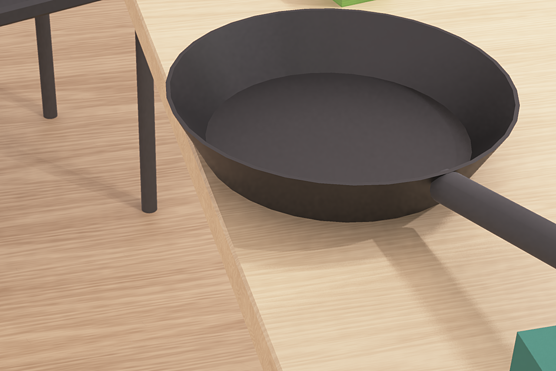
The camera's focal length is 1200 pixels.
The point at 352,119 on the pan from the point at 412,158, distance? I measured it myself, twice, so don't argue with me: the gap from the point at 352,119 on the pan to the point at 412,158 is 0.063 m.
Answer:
0.063 m
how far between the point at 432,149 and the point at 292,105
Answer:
0.11 m
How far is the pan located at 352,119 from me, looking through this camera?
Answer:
0.862 m
